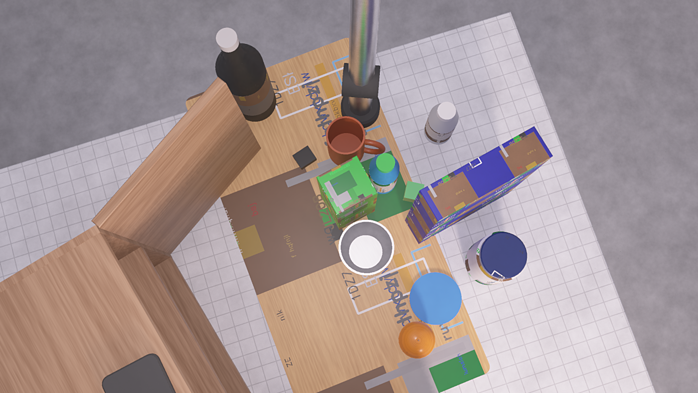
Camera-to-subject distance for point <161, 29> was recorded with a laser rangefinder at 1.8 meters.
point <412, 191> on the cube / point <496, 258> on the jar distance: 0.186 meters.
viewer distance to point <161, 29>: 1.8 meters.
